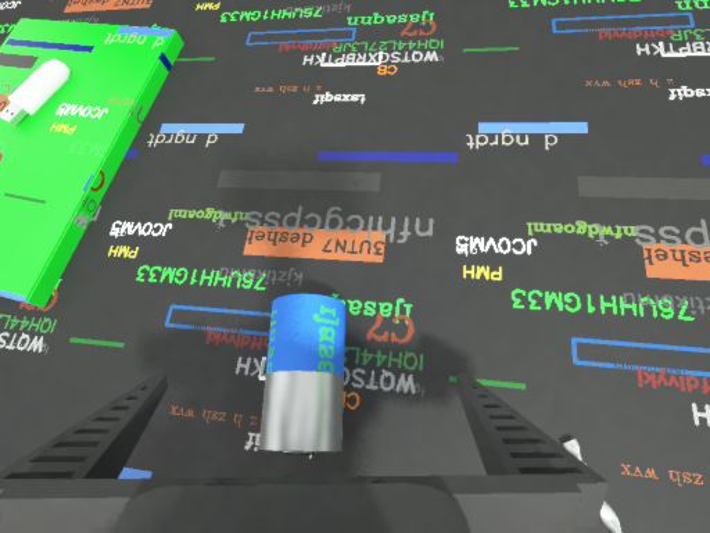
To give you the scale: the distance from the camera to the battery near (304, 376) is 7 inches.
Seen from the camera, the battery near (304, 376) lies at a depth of 7 inches.
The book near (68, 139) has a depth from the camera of 11.1 inches.
